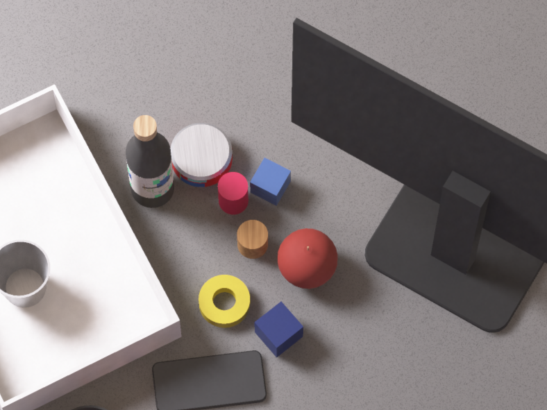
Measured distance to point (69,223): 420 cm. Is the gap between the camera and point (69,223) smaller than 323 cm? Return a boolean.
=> False
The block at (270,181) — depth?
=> 418 cm.
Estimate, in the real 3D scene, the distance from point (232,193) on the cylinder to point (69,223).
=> 27 cm.
